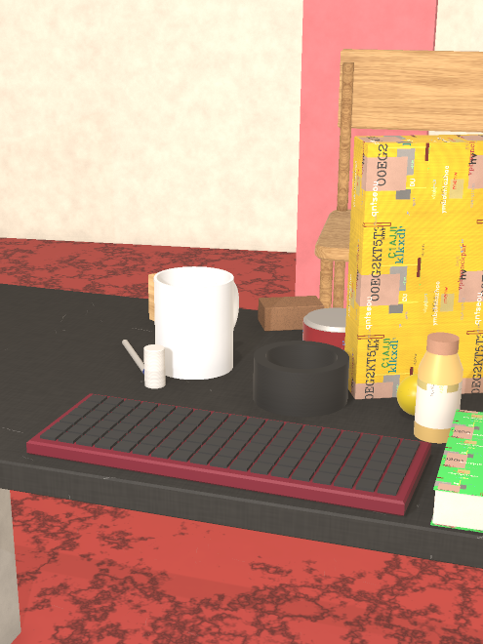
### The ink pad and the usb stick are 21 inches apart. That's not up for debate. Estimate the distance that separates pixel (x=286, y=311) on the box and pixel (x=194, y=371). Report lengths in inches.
8.1 inches

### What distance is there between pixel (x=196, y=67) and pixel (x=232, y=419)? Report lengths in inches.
124.6 inches

